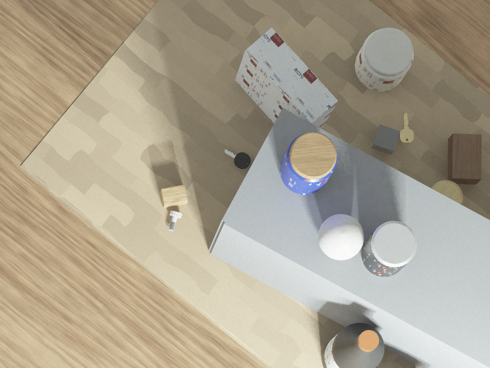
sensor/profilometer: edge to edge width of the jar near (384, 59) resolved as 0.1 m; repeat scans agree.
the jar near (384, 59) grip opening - 0.1 m
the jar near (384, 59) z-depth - 4.84 m
